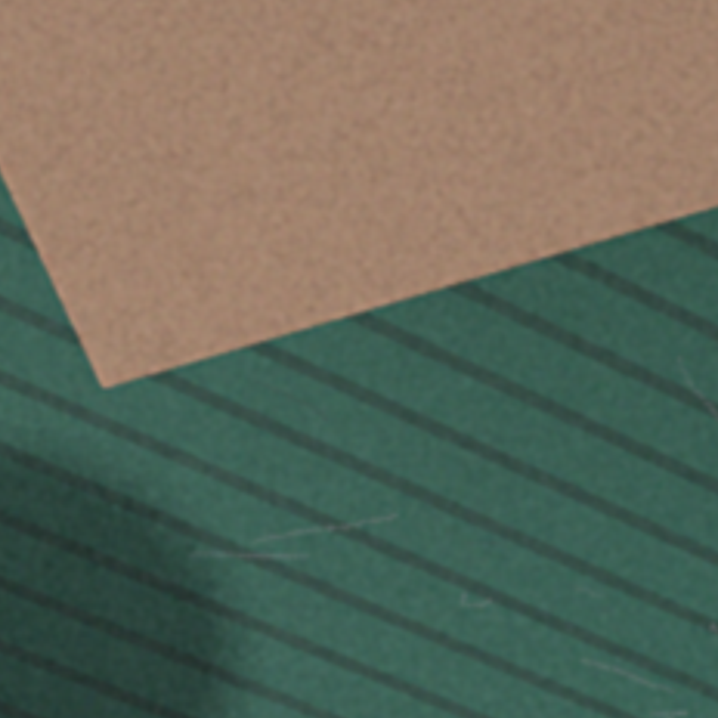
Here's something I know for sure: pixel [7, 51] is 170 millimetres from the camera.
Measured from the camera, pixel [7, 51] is 170 millimetres away.
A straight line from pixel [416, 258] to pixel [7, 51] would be 49 millimetres long.
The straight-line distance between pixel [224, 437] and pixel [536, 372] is 57 millimetres.
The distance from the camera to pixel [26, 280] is 274 millimetres.
